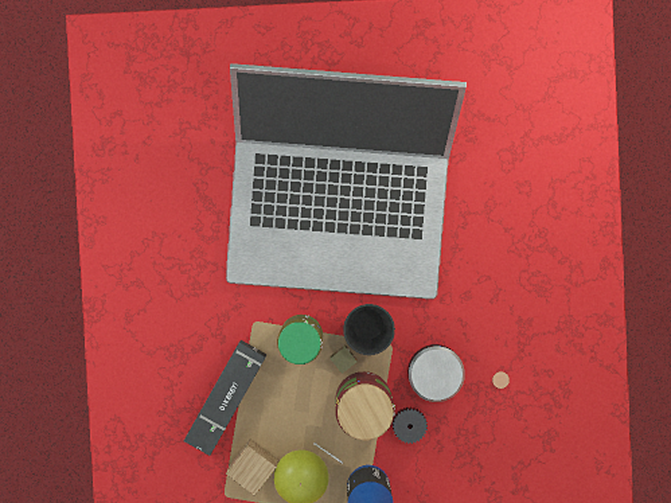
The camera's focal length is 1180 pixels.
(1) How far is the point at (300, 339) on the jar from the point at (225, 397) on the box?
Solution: ~0.17 meters
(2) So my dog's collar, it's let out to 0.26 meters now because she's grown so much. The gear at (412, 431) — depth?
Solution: ~1.79 meters
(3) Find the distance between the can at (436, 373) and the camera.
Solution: ~1.78 meters
